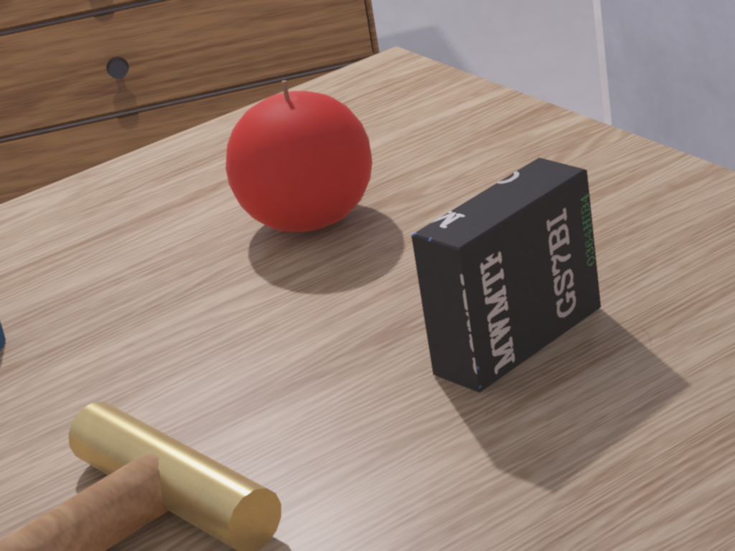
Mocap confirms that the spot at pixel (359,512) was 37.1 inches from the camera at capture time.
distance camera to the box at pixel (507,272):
40.1 inches
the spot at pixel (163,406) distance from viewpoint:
42.1 inches
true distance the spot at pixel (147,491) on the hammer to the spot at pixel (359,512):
4.5 inches
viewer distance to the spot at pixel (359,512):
37.1 inches
